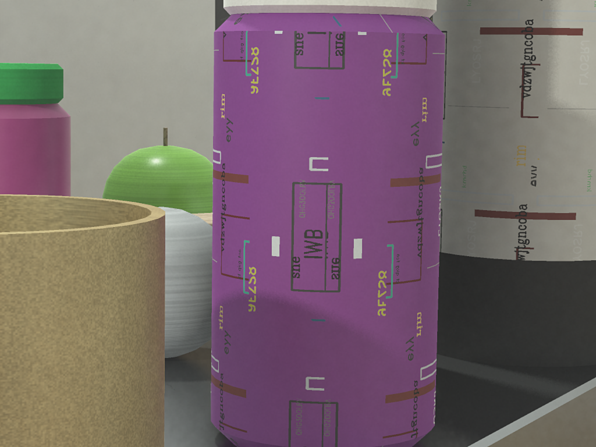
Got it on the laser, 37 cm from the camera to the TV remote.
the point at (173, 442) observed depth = 41.2 cm.
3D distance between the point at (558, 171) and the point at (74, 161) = 348.9 cm.
